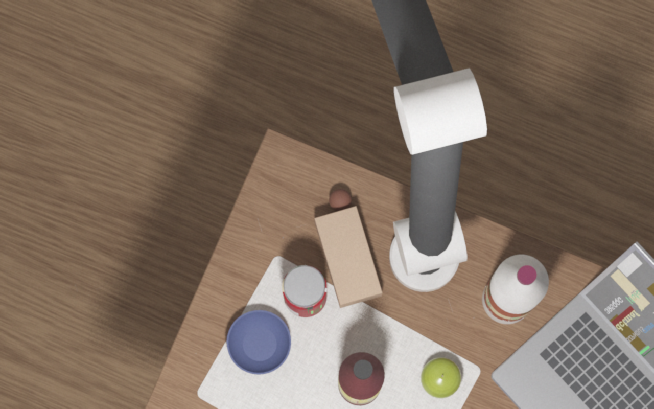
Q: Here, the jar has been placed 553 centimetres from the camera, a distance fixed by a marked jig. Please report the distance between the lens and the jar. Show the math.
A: Depth ≈ 553.0 cm, as given
No estimate is needed, so the answer is 553.0 cm.
